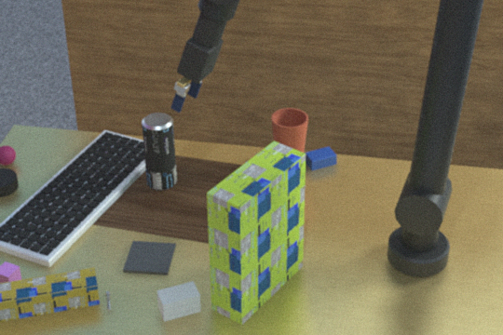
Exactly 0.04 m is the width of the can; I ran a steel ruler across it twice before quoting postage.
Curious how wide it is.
0.04 m

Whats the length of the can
about 0.11 m

